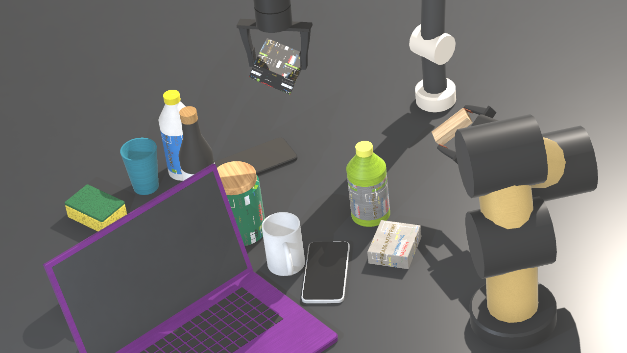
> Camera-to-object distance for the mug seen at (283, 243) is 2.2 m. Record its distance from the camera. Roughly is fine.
2.2 m.
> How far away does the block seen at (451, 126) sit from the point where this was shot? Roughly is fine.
2.3 m.
